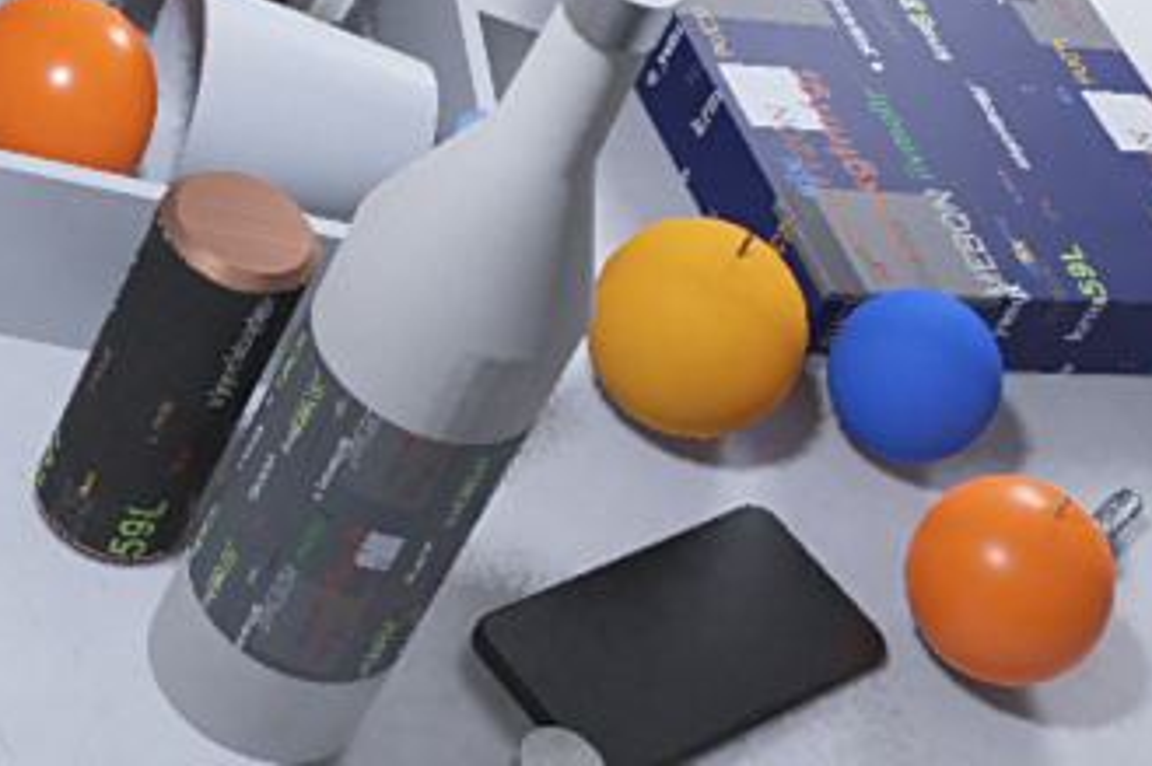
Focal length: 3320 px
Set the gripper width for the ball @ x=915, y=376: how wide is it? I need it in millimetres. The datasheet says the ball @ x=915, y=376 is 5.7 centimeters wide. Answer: 57 millimeters.
